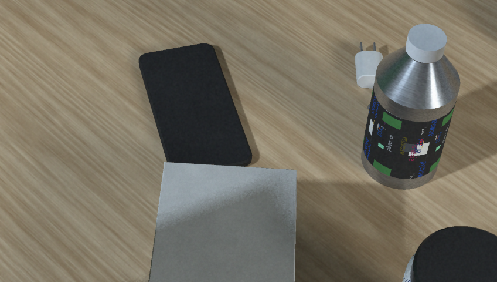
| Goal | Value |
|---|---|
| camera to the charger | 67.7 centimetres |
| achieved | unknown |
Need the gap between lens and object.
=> about 94.6 centimetres
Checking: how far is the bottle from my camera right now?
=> about 80.2 centimetres
